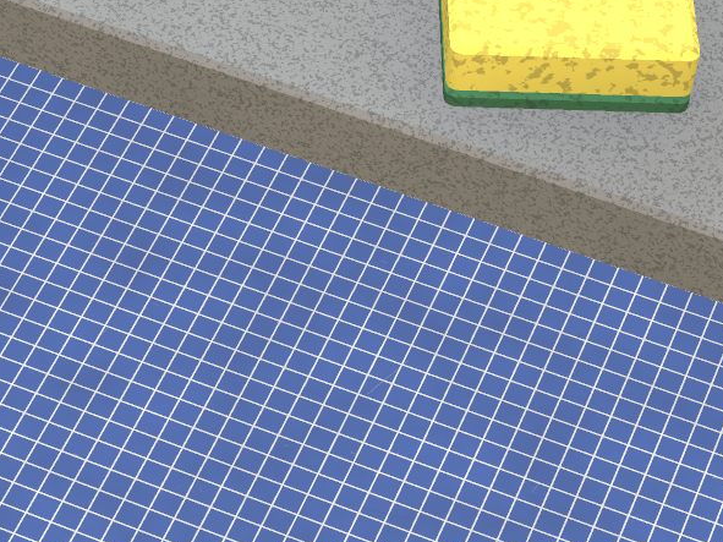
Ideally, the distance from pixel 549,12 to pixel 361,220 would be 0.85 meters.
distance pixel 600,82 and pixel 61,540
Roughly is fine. 1.02 meters
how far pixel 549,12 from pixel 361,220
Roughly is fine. 1.14 meters
